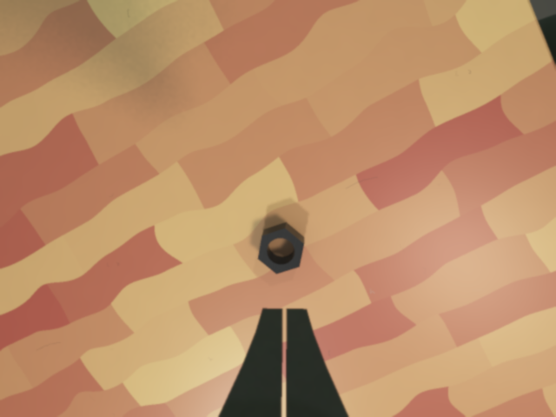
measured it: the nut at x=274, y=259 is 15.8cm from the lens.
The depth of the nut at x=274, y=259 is 15.8cm.
